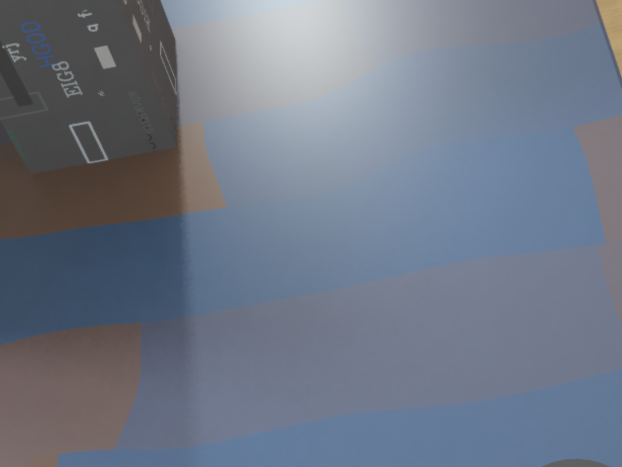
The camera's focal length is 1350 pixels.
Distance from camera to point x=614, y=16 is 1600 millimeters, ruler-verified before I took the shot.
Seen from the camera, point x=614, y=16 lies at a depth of 1600 millimeters.
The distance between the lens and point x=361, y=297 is 508 millimeters.
